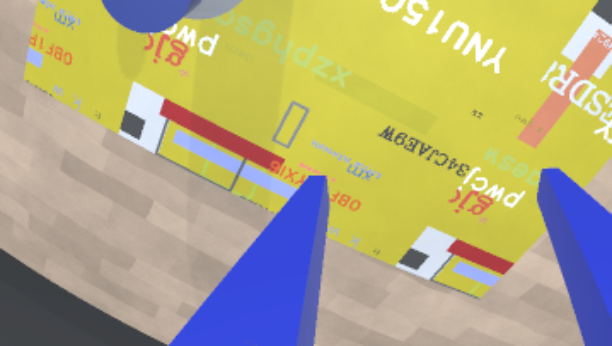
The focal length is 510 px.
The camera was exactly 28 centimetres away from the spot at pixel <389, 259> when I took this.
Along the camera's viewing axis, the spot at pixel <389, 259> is 28 centimetres out.
